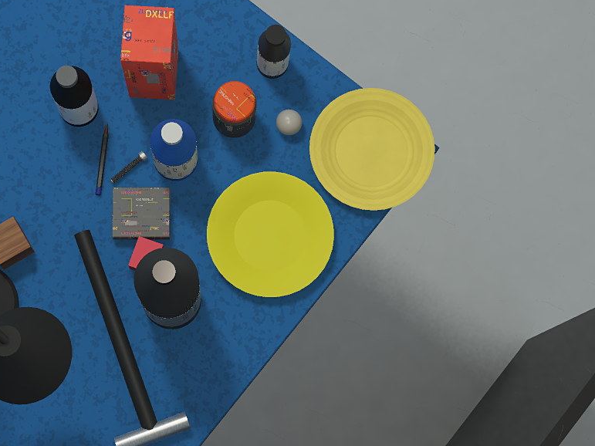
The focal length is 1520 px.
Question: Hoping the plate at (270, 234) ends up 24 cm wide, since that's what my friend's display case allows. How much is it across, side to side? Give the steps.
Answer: Distance from the camera ~ 227.9 cm
Edge pixels: (207, 234), (333, 234)
Size in pixels = 333 - 207 = 126 px
Physical size = distance from the camera * size in pixels / focal length = 227.9 * 126 / 1520 = 18.9 cm
